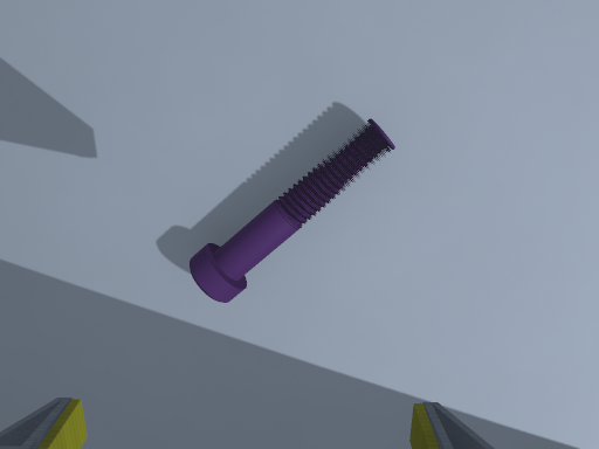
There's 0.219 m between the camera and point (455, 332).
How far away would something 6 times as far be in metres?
Going by the figure you gave, it's 1.314 m.
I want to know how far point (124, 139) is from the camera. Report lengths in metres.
The depth is 0.193 m.
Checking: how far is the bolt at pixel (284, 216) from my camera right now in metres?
Depth: 0.182 m.
